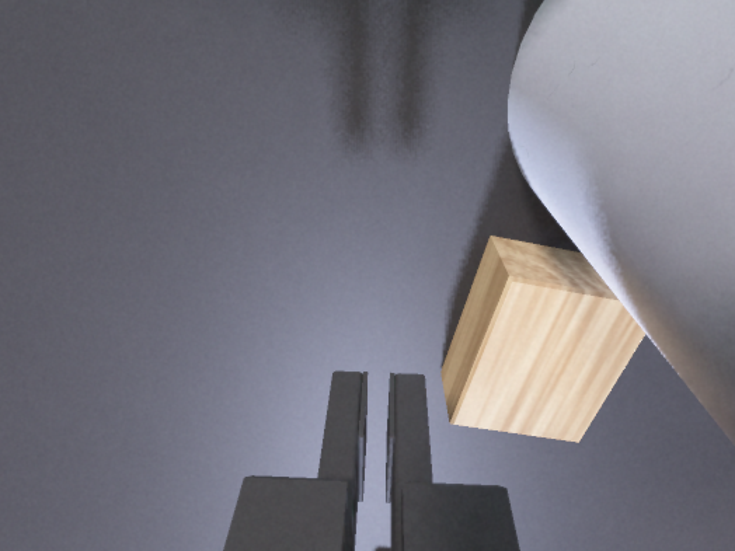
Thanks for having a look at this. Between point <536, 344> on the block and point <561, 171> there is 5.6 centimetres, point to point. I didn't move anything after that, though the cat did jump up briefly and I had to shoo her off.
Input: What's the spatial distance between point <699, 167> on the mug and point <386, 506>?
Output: 19 centimetres
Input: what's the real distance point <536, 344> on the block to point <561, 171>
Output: It comes to 5.6 centimetres.
